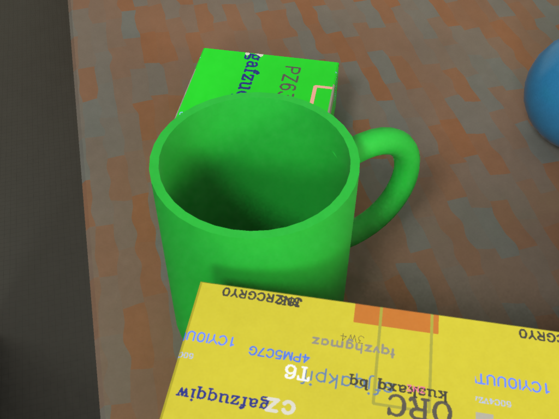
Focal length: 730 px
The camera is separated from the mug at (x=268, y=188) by 0.288 m.
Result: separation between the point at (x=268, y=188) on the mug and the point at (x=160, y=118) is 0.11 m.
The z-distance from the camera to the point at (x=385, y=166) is 0.36 m.
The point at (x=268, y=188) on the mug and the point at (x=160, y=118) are 0.11 m apart.
